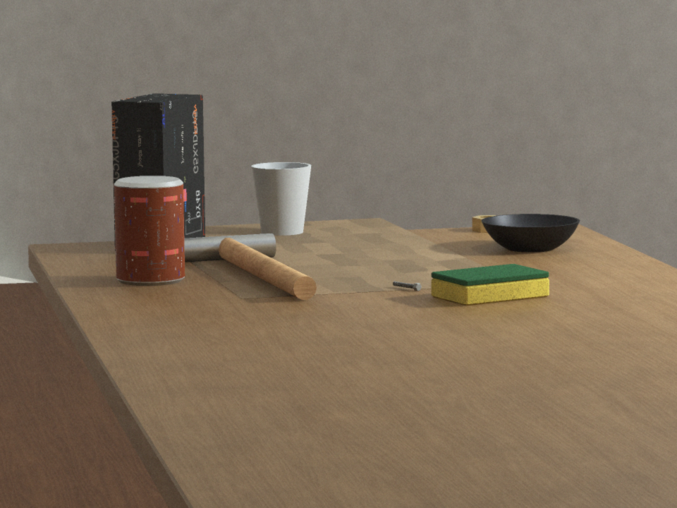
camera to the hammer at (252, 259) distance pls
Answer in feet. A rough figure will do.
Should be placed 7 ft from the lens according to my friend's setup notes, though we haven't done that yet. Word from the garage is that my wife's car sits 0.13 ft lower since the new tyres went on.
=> Its depth is about 9 ft.
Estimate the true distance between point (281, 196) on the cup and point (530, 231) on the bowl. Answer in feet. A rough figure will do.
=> It comes to 1 ft.
